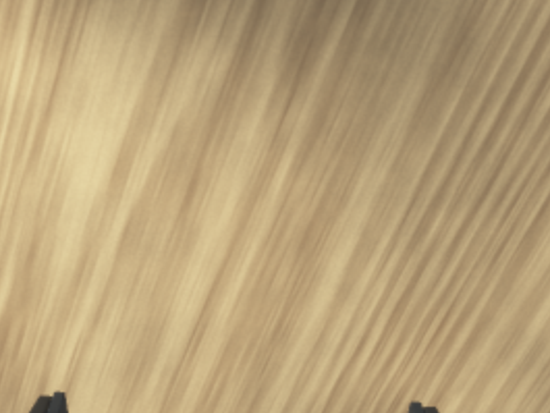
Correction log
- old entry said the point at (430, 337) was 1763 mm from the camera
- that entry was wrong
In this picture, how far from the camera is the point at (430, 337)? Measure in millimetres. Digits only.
207
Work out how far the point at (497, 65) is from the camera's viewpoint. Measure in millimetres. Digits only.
182
